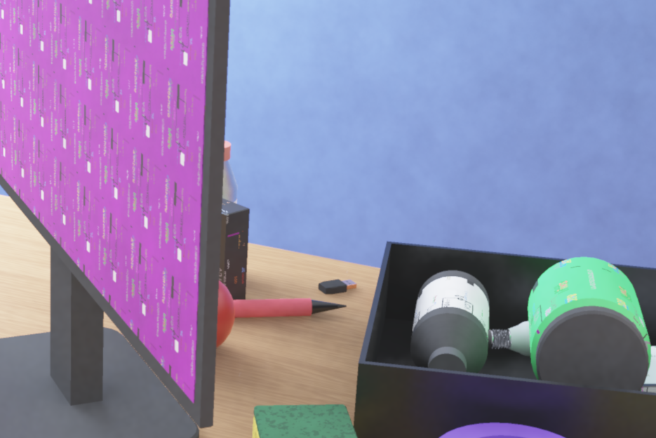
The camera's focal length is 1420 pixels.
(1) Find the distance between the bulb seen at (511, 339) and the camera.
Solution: 120.8 cm.
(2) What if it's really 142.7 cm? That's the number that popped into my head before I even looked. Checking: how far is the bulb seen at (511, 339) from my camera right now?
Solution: 120.8 cm.
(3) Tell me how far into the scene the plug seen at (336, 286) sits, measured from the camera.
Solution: 133.3 cm.
